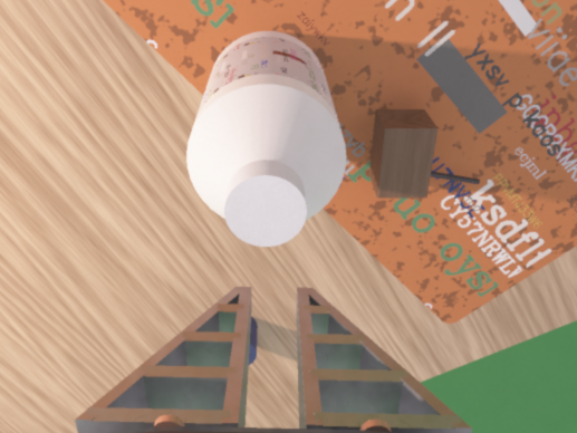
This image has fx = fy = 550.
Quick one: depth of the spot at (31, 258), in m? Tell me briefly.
0.379 m from the camera.
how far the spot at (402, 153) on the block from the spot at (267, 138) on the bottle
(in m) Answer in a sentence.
The distance is about 0.123 m.
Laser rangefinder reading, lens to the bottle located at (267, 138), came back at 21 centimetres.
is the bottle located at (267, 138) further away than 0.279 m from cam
No
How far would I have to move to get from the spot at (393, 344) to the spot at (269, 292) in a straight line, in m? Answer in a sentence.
I get 0.106 m.
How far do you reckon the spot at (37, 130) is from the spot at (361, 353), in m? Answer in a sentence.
I get 0.279 m.
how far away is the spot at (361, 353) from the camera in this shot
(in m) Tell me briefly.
0.126 m from the camera.
